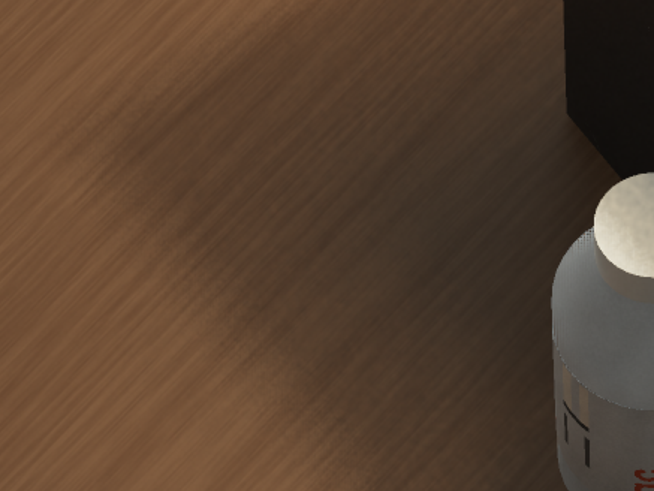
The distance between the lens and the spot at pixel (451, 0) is 1.48 meters.
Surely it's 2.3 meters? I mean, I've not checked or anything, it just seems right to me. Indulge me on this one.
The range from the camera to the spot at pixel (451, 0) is 1.48 meters.
